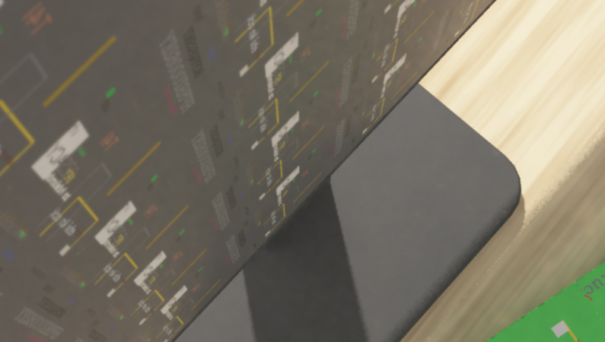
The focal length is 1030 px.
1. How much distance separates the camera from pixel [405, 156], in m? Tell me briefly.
Somewhere near 0.607m.
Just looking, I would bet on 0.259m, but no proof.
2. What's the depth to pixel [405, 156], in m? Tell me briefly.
Estimated at 0.607m.
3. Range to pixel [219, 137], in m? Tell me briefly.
It's roughly 0.322m from the lens.
